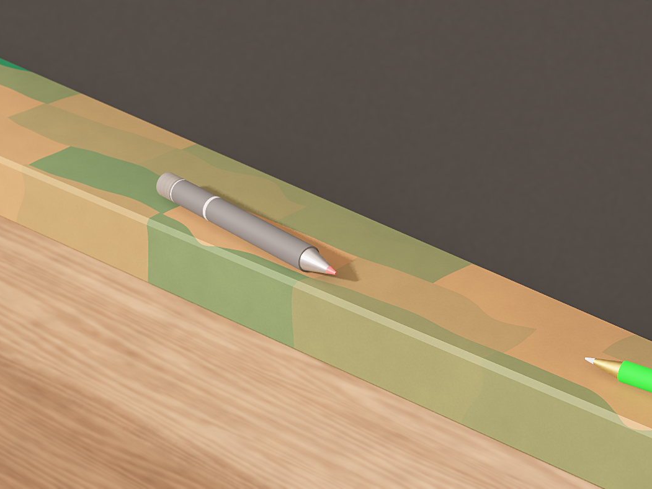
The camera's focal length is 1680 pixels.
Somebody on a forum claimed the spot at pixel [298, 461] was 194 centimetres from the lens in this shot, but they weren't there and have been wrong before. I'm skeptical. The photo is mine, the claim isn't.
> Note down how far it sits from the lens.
205 centimetres.
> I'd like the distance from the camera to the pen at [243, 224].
65 centimetres.
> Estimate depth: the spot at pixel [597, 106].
58 centimetres.
